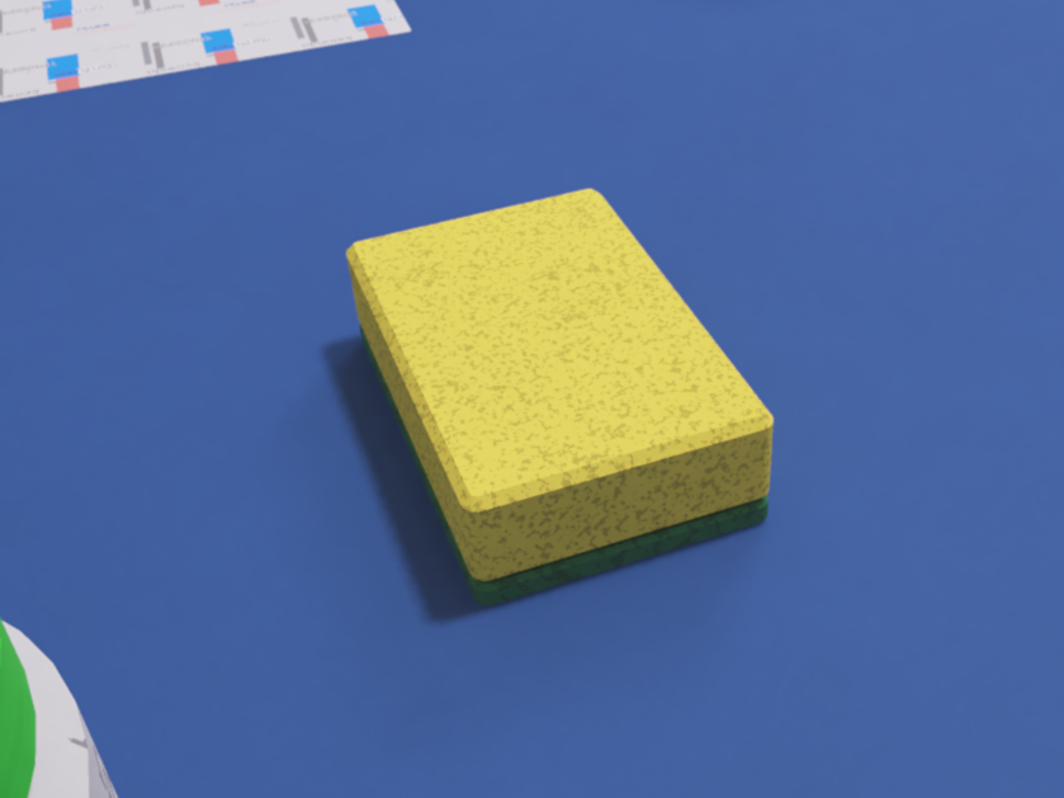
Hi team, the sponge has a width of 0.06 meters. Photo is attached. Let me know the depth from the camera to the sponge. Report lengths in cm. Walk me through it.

True size = 6.0 cm (given)
Opposite edges: (401, 431), (710, 335)
Size in the image = sqrt((710 - 401)^2 + (431 - 335)^2) = 324 px
Focal length: about 1370 px
Distance from the camera = focal length * true size / size in the image = 1370 * 6.0 / 324 = 25.4 cm
